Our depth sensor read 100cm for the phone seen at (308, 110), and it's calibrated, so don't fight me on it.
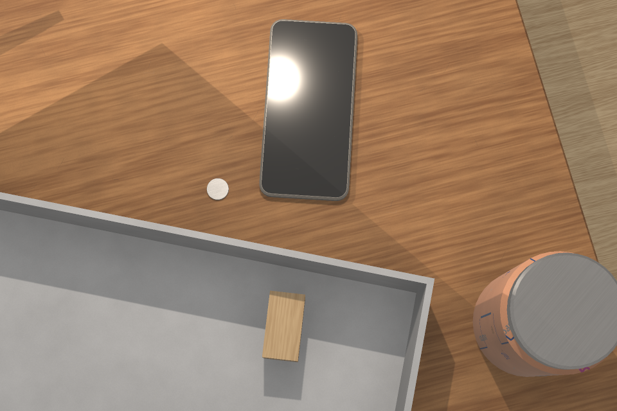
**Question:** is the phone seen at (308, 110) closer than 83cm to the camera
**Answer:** no

